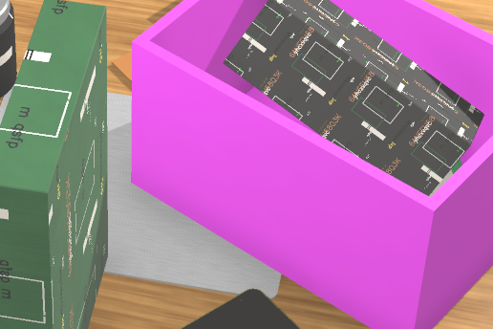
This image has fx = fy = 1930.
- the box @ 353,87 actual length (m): 0.2
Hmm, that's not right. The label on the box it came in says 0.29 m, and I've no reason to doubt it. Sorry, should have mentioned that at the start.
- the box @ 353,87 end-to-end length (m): 0.29
